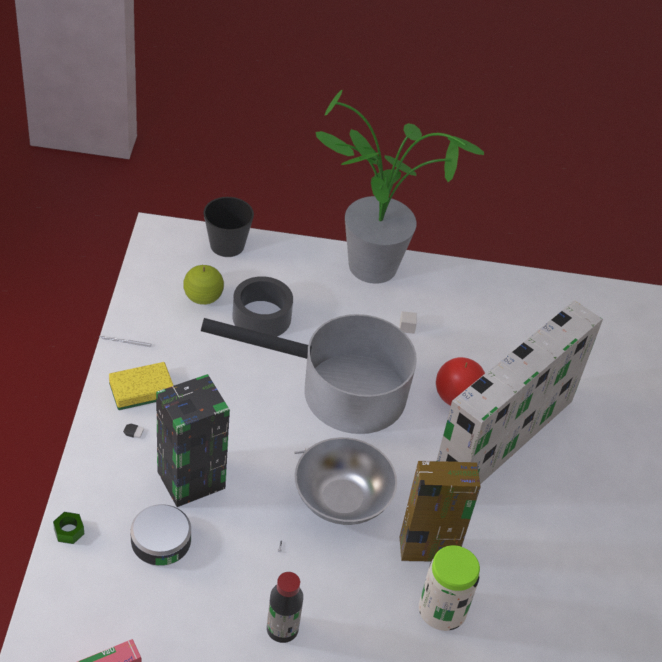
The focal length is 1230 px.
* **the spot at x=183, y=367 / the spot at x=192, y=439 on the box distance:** 1 foot.
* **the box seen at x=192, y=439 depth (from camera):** 5.6 feet.
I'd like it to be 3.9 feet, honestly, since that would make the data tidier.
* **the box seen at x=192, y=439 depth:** 5.6 feet.
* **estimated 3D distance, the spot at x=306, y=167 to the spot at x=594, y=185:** 2.7 feet.
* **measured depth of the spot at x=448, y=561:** 5.4 feet.
